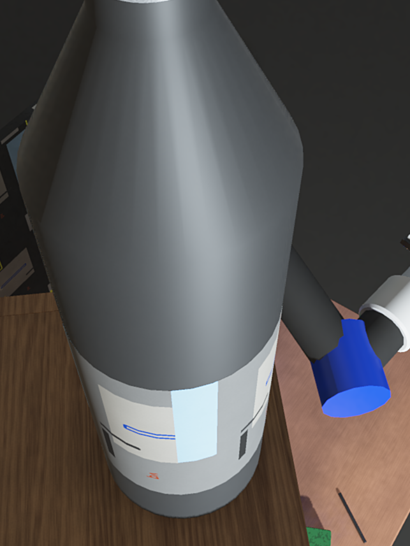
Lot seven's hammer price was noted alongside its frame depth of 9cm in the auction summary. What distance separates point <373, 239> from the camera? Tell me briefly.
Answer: 234.1cm from the camera.
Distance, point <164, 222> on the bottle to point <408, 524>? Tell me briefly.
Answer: Approximately 183cm.
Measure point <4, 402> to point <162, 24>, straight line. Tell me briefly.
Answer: Around 31.2cm.
